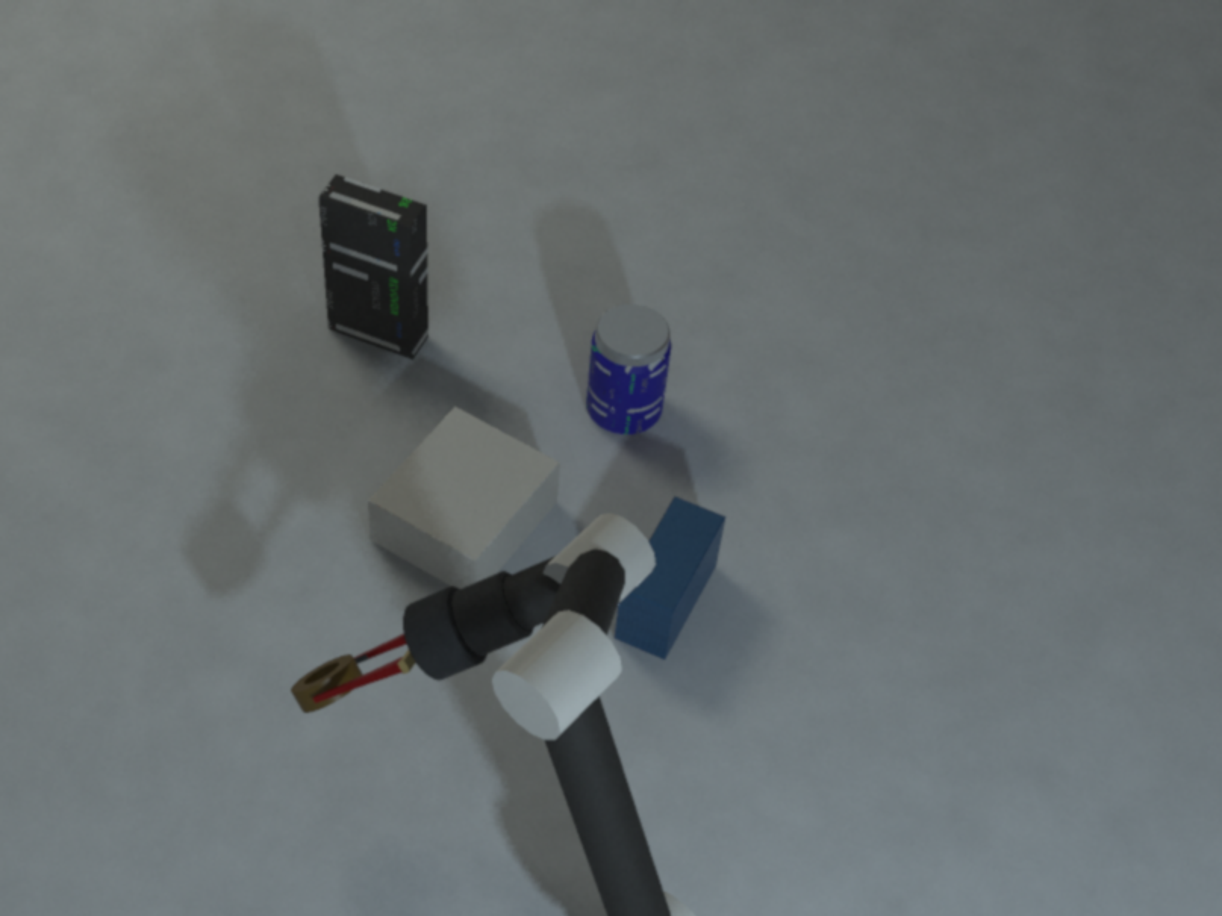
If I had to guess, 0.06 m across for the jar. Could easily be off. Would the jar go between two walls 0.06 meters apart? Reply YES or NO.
NO
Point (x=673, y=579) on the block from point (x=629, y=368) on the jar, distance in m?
0.23 meters
